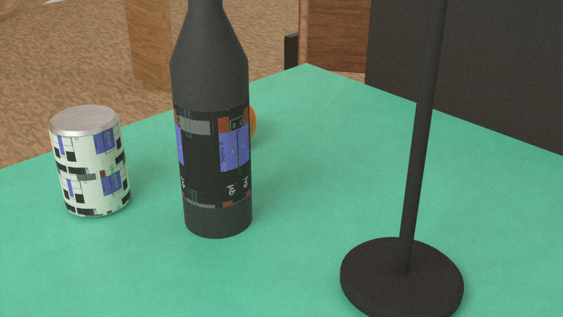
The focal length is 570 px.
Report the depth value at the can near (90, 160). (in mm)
606 mm
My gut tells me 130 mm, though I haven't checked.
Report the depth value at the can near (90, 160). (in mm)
606 mm
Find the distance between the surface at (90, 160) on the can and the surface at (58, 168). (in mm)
46 mm
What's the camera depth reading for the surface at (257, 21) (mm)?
4443 mm
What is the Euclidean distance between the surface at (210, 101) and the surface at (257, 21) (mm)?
4037 mm
